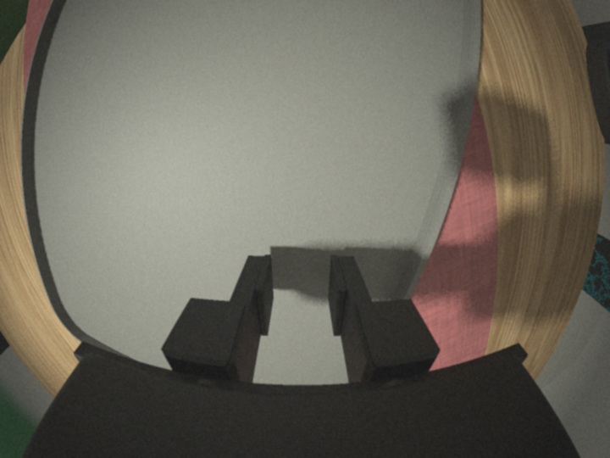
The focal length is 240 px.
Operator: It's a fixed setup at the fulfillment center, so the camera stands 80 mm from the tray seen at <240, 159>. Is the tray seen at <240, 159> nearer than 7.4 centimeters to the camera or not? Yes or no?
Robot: no
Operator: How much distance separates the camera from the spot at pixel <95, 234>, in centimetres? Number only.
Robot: 9.1
